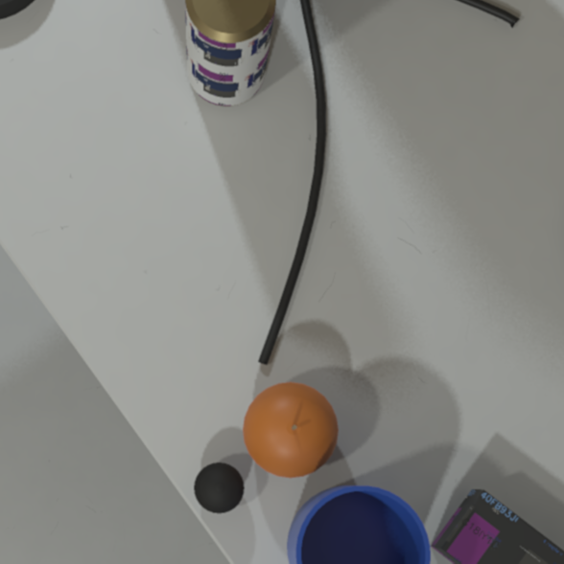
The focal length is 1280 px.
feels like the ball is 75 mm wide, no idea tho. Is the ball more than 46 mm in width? Nope
